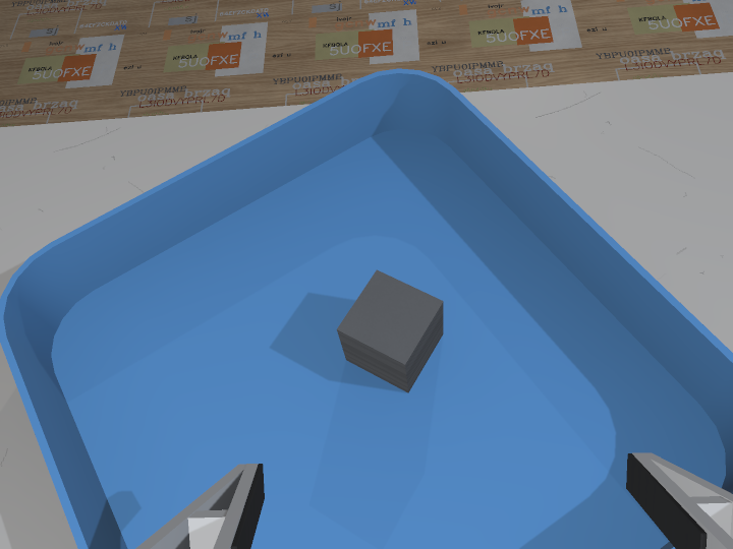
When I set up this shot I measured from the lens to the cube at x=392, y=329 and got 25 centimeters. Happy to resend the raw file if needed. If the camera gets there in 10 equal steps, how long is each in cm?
2.5 centimeters.
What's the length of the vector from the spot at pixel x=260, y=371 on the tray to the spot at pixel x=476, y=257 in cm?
10.6 centimeters.
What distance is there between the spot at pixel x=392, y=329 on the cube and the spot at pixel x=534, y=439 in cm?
6.8 centimeters.
